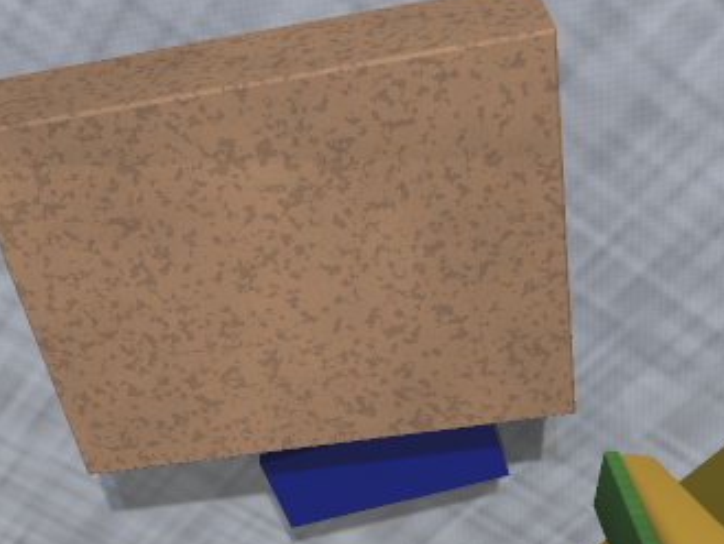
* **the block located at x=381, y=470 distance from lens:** 313 millimeters
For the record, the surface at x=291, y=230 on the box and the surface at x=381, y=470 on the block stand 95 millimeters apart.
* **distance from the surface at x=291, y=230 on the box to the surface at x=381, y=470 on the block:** 95 millimeters
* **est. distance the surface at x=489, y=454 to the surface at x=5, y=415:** 148 millimeters
